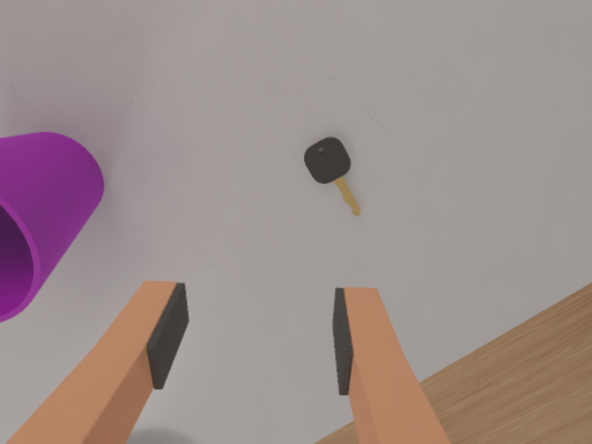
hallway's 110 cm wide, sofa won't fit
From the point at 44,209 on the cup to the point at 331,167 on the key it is 16 cm.
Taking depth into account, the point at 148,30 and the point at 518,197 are 25 cm apart.
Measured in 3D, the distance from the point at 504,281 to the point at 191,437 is 30 cm.
